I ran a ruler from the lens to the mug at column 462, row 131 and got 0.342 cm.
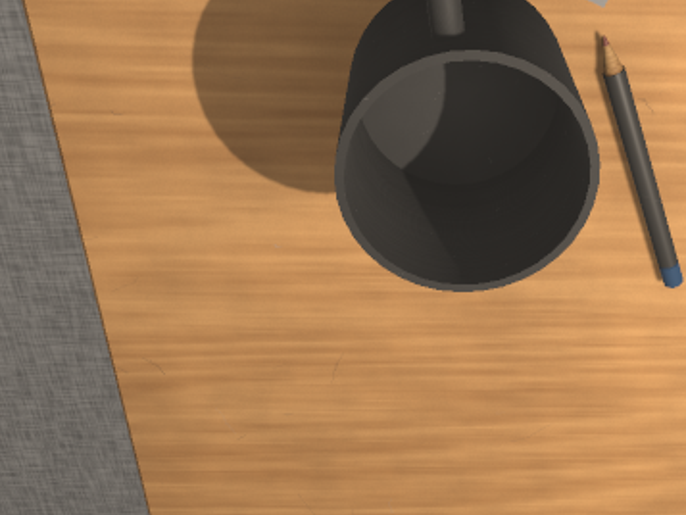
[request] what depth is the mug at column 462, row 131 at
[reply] That 0.342 cm doesn't fit this picture. I'd estimate 0.342m.
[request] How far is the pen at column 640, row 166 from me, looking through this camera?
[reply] About 0.339m.
